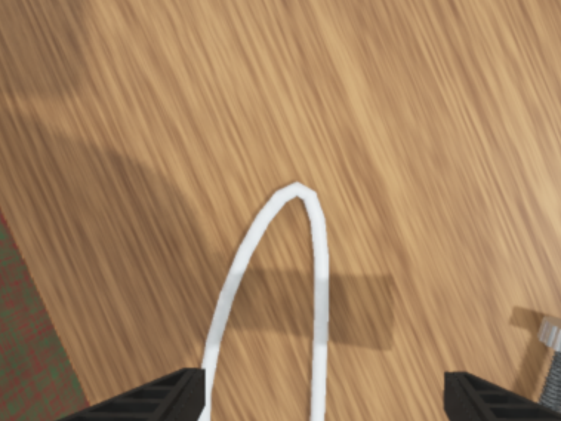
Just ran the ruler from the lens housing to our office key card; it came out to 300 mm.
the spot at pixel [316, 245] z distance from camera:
169 mm
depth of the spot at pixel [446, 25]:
159 mm
